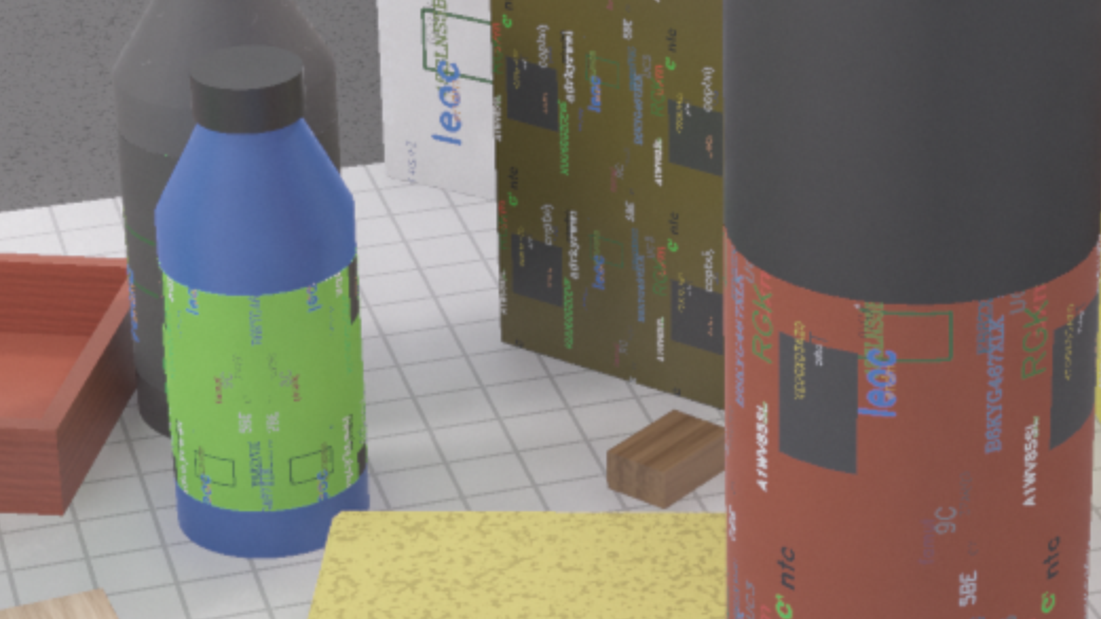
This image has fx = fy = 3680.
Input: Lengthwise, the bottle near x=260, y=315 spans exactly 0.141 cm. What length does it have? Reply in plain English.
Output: It looks closer to 0.141m, so I'd double-check that 0.141 cm.
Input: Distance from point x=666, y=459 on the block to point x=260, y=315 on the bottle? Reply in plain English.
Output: It comes to 0.128m.
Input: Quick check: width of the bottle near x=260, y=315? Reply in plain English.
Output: Just about 0.051m.
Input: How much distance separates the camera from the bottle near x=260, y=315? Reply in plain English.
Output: About 0.981m.
